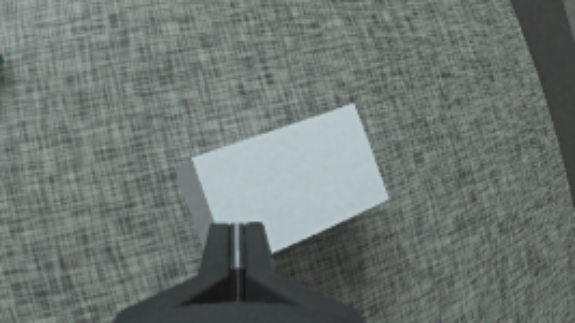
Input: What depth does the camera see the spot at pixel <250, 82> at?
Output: It's 7.9 inches away.
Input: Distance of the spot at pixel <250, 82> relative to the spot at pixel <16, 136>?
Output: approx 4 inches
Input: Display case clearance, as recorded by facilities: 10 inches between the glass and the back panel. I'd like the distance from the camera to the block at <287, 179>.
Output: The depth is 6.3 inches.
